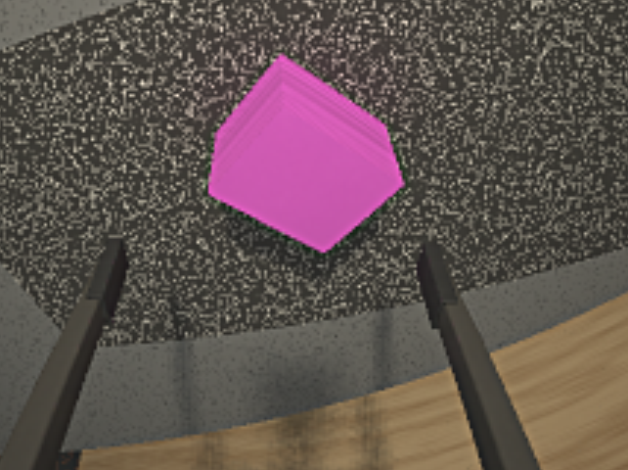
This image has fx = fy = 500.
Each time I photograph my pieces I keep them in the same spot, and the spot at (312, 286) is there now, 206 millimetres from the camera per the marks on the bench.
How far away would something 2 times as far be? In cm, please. 41.2cm
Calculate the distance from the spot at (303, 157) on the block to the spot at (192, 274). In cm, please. Approx. 9.4cm
